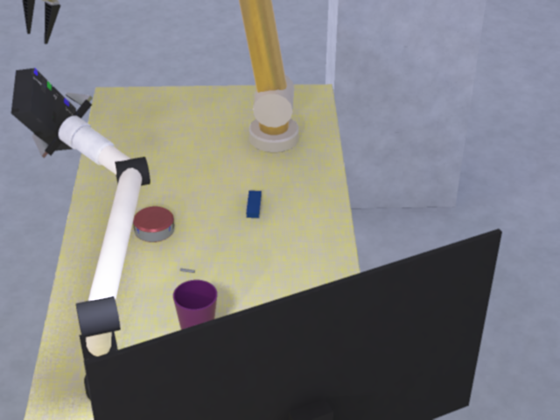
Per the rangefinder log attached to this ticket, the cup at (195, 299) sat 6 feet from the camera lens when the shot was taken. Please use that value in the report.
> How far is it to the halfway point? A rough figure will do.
3 feet
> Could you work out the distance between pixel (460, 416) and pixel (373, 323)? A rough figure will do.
5 feet
